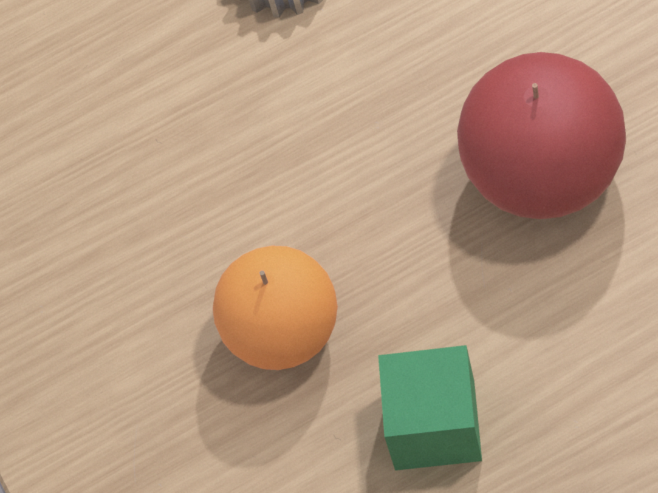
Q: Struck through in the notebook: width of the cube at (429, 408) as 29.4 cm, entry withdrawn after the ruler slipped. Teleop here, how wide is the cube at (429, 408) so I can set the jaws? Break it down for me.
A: Distance from the camera ~ 110.6 cm
Edges: (383, 413), (476, 402)
Span in the image = sqrt((476 - 383)**2 + (413 - 402)**2) = 94 px
Focal length ~ 2410 px
True span = distance from the camera * span in the image / focal length = 110.6 * 94 / 2410 = 4.3 cm
